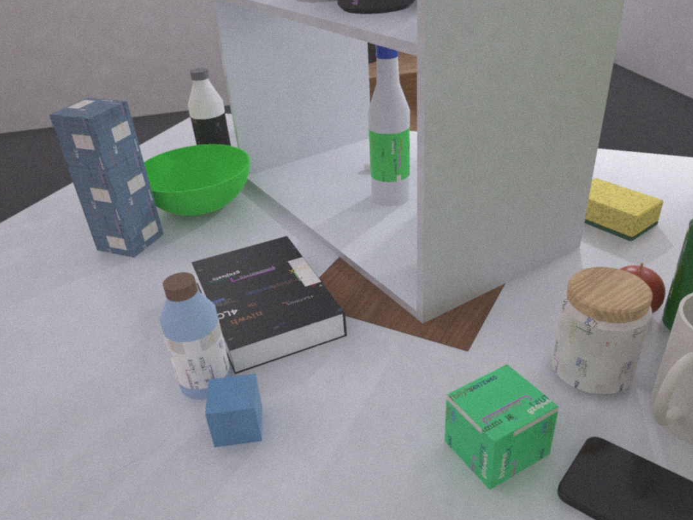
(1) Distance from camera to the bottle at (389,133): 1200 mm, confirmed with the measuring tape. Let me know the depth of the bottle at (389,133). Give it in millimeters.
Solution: 1200 mm
